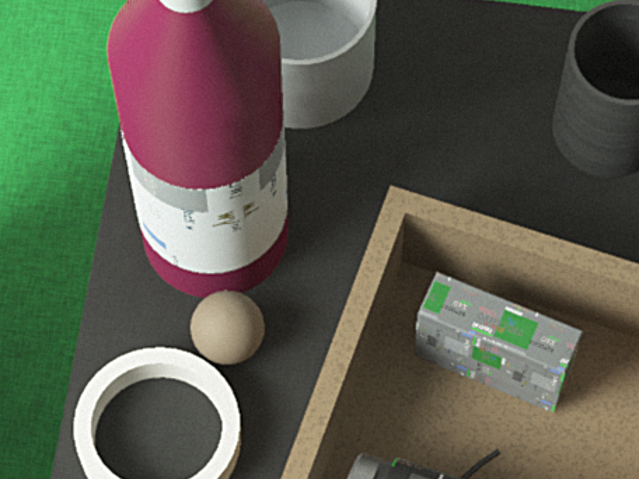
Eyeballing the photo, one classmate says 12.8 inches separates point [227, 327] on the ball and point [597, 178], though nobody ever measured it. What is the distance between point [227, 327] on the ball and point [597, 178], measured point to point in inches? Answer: approximately 10 inches
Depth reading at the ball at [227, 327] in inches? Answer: approximately 49.7 inches
